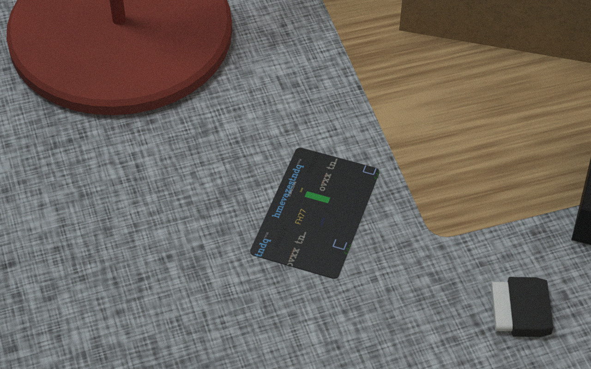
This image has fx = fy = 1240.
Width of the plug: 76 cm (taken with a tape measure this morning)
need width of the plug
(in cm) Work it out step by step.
76 cm can't be right, so I'll go by the picture.
Depth ≈ 68.5 cm
Edges: (493, 310), (550, 304)
Span in pixels = √((550 − 493)² + (310 − 304)²) = 57 px
Actual span = depth × span in pixels / focal length = 68.5 × 57 / 1240 = 3.1 cm
